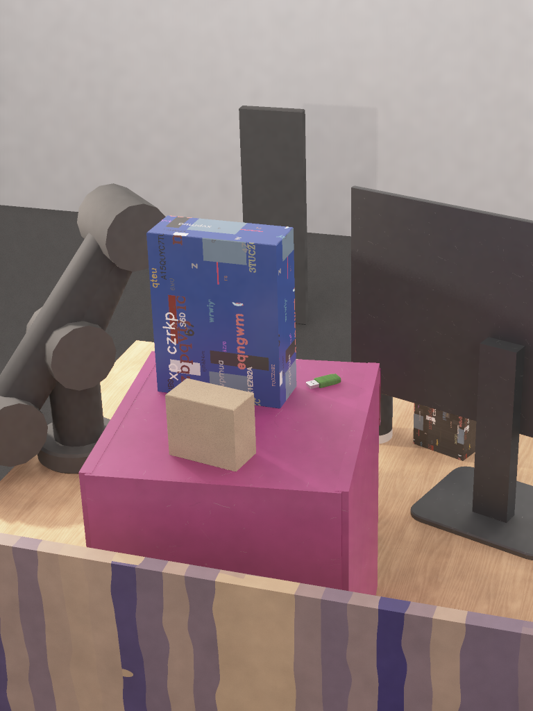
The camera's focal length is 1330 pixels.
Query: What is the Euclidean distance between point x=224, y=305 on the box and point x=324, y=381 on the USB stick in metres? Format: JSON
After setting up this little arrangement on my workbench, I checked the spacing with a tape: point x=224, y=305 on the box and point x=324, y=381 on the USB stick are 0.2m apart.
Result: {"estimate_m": 0.2}
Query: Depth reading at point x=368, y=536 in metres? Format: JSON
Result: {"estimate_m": 1.96}
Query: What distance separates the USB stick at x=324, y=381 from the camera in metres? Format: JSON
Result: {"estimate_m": 1.92}
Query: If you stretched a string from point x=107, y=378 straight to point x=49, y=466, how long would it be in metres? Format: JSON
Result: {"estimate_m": 0.4}
